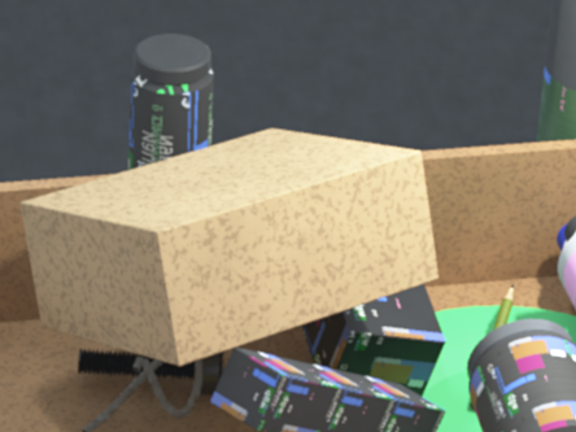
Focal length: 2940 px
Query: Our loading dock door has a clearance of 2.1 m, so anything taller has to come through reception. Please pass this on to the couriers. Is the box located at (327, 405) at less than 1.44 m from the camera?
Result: no
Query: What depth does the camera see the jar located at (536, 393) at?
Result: about 2 m
